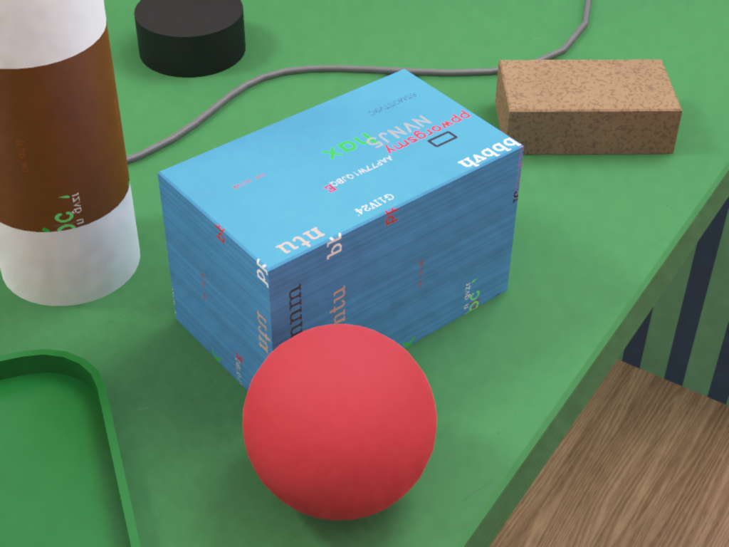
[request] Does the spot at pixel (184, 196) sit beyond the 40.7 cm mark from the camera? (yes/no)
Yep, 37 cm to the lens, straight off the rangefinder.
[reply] no
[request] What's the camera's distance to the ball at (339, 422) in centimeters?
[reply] The ball at (339, 422) sits 32 cm from the camera.
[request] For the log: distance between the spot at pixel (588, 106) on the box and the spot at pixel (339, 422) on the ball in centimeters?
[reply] A straight line from the spot at pixel (588, 106) on the box to the spot at pixel (339, 422) on the ball would be 22 cm long.
